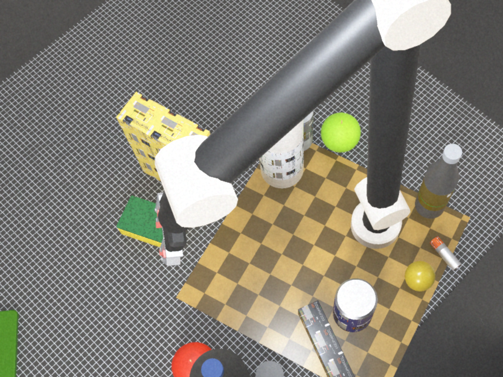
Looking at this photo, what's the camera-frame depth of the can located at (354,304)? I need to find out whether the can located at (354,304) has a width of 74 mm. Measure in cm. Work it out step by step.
True size ≈ 7.2 cm
Edges: (334, 301), (375, 308)
Apparent size = √((375 - 334)² + (308 - 301)²) = 42 px
Focal length ≈ 690 px
Depth = focal length · true size / apparent size = 690 · 7.2 / 42 = 118.3 cm
